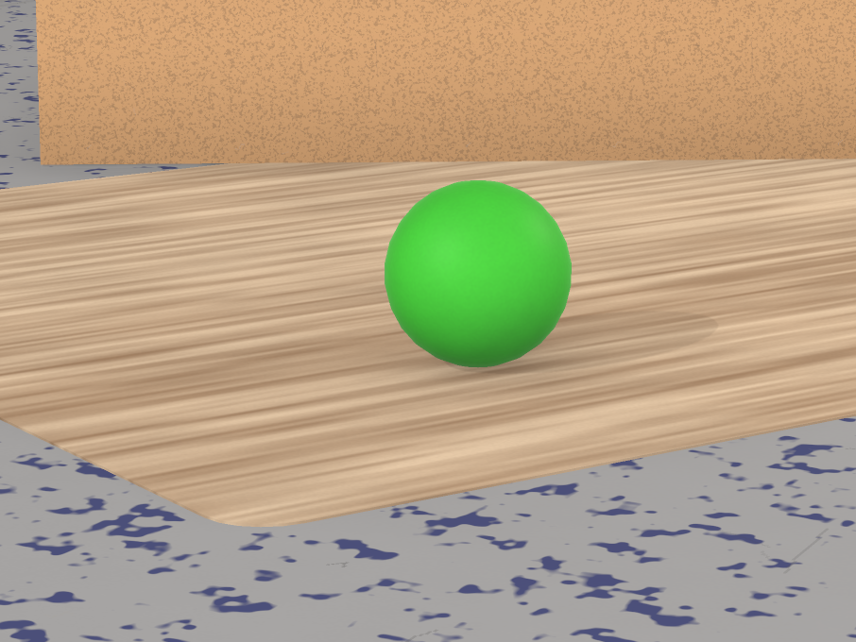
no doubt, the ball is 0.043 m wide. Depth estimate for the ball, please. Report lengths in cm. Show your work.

Real span ≈ 4.3 cm (from the question)
Edge pixels: (385, 273), (571, 273)
Span in the image = 571 − 385 = 186 px
Focal length ≈ 3050 px
Distance = focal length × real span ÷ span in the image = 3050 × 4.3 ÷ 186 = 70.5 cm
